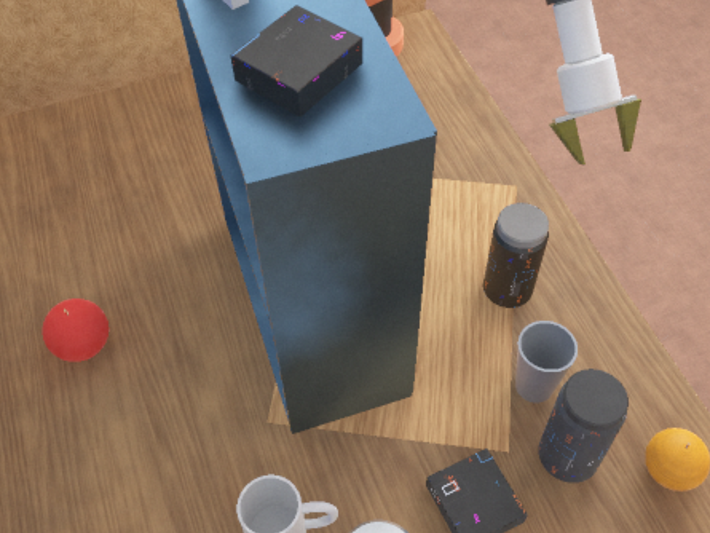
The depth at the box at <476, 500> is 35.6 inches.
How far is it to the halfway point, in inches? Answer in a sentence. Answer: That comes to 17.8 inches.
